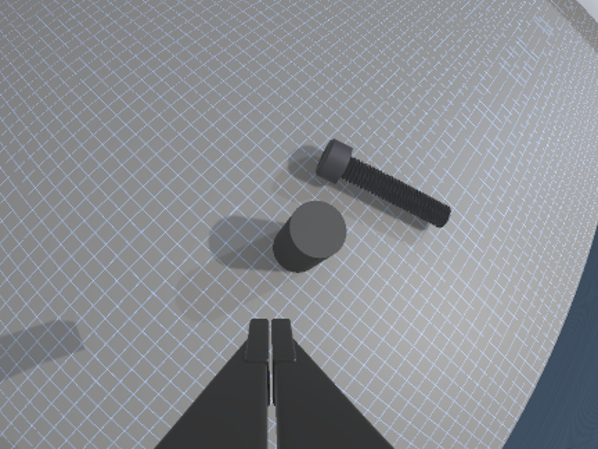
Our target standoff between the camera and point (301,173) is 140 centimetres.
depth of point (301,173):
30.6 centimetres.
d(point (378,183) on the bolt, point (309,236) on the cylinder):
8.8 centimetres.
